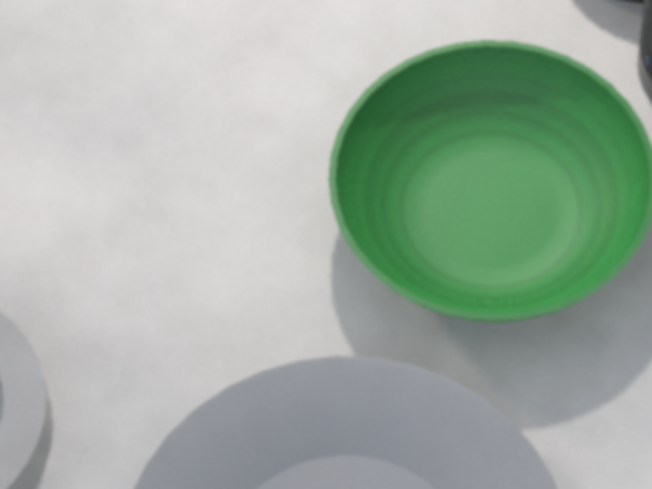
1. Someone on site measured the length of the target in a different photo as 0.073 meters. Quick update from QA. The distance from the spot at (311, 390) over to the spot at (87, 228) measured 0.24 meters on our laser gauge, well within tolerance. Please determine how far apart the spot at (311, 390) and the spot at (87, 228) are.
0.24 meters.
